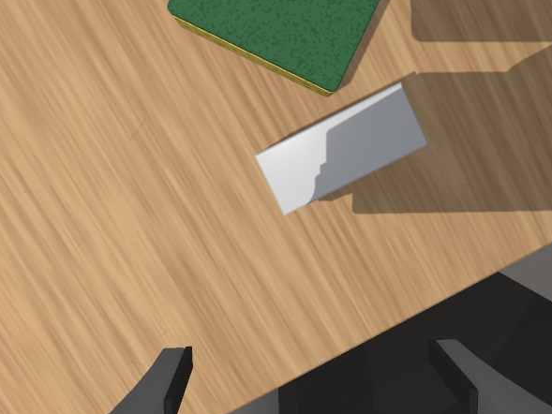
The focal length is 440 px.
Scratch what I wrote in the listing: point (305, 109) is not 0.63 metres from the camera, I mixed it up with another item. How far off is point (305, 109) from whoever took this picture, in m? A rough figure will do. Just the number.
0.24
